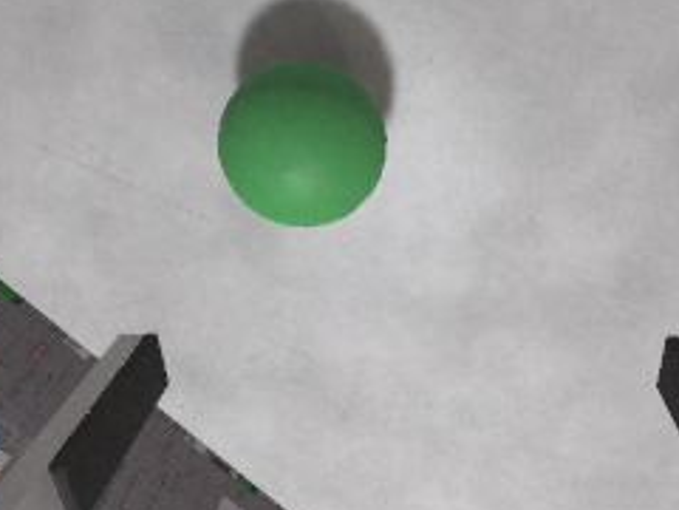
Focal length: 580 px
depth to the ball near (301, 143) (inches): 7.9
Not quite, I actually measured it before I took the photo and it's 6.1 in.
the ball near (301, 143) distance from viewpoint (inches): 6.1
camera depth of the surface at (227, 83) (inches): 7.9
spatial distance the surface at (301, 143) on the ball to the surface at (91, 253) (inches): 5
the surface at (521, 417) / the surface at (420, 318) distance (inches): 2.8
